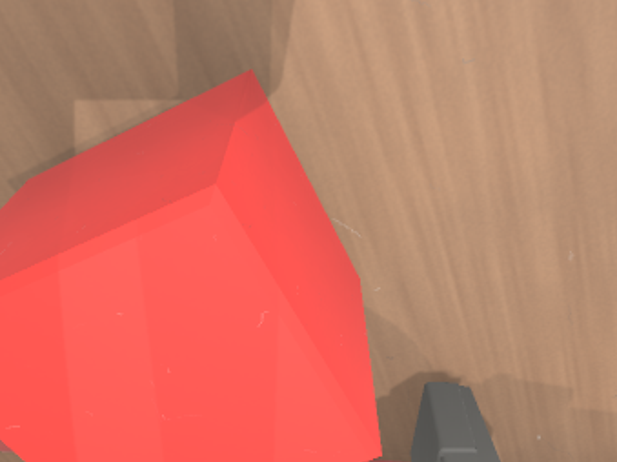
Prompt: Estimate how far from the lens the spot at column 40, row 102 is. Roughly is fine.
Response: The depth of the spot at column 40, row 102 is 0.1m.

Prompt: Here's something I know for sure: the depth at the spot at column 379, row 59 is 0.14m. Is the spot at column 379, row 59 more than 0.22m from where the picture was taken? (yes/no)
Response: No.

